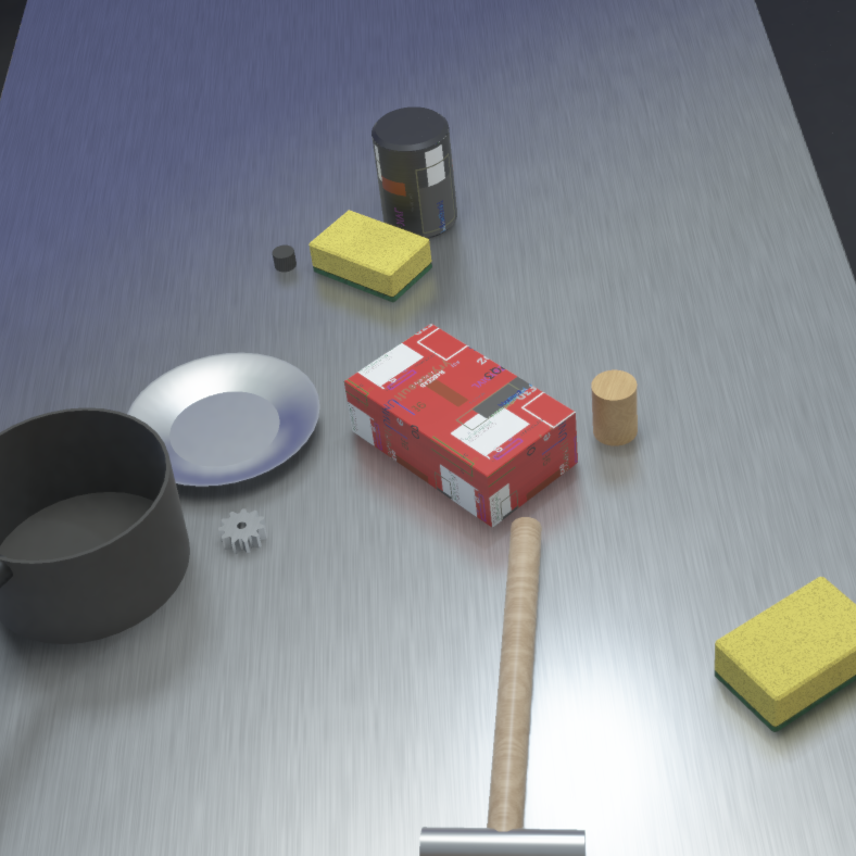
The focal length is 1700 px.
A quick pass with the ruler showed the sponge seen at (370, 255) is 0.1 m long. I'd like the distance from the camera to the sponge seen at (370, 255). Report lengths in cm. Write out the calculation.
Actual span = 10.0 cm (as stated)
Edge pixels: (320, 236), (423, 275)
Span in the image = sqrt((423 - 320)^2 + (275 - 236)^2) = 110 px
Distance from the camera = focal length * actual span / span in the image = 1700 * 10.0 / 110 = 154.5 cm
